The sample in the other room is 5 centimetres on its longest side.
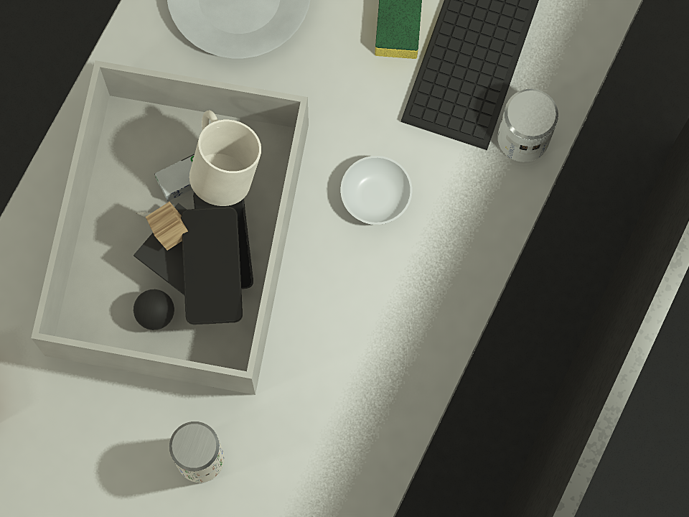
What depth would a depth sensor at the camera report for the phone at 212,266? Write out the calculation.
Real span ≈ 16.1 cm
Edges: (208, 208), (214, 323)
Span in pixels = √((214 - 208)² + (323 - 208)²) = 115 px
Focal length ≈ 1790 px
Depth = focal length · real span / span in pixels = 1790 · 16.1 / 115 = 250.6 cm
